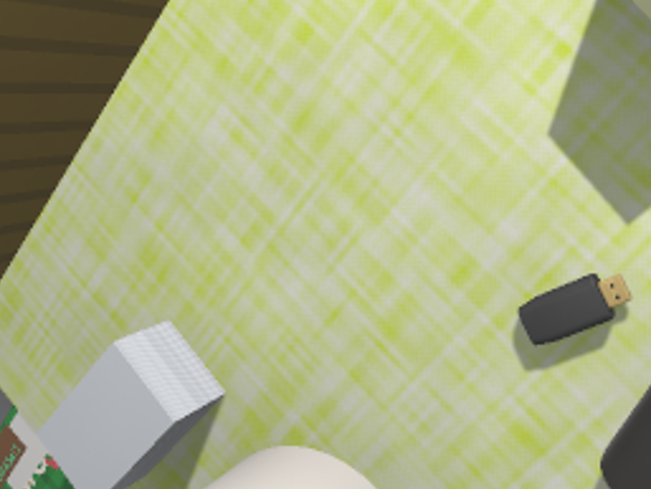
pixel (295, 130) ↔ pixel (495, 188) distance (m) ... 0.073
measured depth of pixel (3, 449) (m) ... 0.368
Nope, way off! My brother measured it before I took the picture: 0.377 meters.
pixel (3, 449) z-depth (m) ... 0.377
